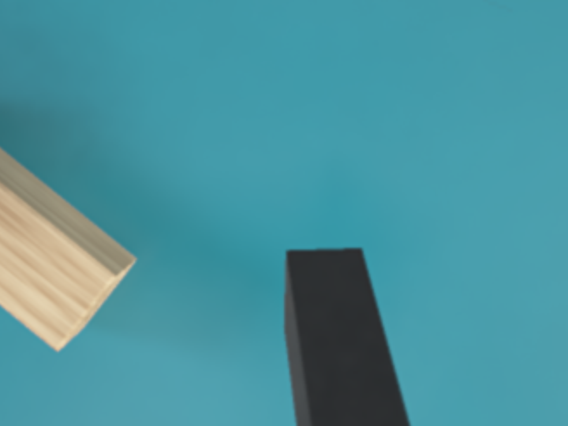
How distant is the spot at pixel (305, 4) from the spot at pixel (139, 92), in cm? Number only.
3.9
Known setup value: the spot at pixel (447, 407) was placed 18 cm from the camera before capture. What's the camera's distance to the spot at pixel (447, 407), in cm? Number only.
18
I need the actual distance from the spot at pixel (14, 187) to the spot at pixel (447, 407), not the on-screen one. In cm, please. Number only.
10
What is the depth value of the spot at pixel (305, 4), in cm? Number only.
16.9
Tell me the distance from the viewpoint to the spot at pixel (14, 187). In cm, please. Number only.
16.5
